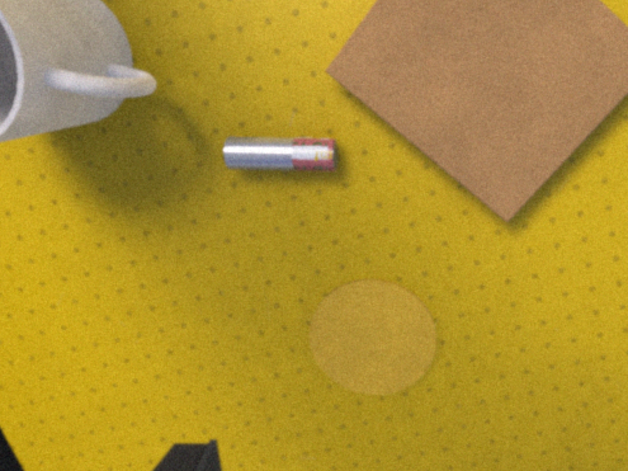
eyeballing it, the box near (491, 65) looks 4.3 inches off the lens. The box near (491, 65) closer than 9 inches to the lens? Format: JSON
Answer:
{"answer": false}
